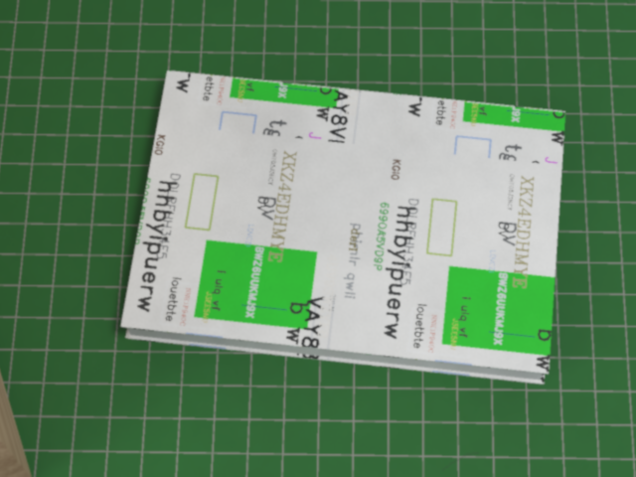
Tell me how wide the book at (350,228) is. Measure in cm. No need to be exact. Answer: 13
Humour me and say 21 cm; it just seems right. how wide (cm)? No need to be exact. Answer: 13
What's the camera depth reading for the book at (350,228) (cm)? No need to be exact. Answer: 68
